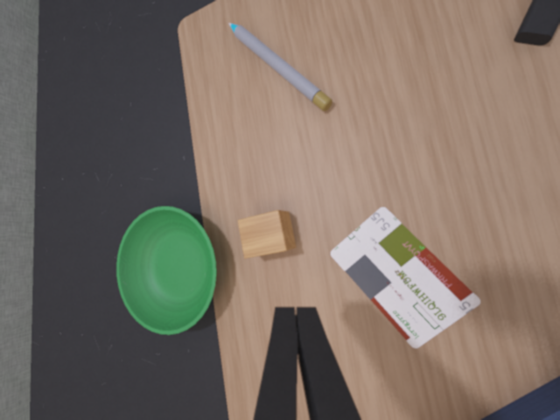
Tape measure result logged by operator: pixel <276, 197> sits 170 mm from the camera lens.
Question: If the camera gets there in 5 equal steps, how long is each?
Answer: 34 mm

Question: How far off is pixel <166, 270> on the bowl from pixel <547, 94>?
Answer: approx. 253 mm

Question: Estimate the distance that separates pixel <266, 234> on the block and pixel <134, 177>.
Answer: approx. 141 mm

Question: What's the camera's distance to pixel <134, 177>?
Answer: approx. 216 mm

